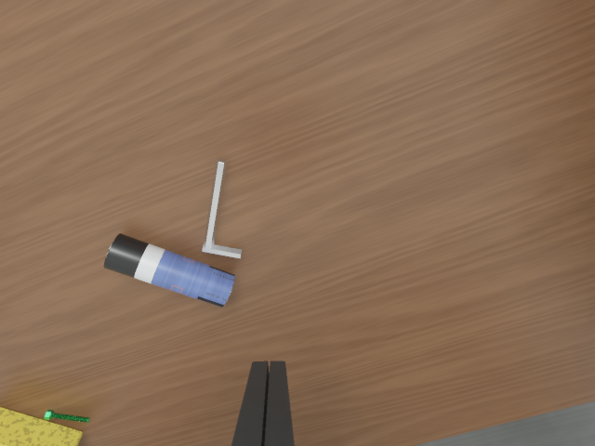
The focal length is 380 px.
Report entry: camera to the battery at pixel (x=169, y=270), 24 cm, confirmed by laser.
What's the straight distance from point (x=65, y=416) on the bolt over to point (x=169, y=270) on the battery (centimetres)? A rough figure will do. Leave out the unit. 21
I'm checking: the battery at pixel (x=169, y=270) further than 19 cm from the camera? Yes
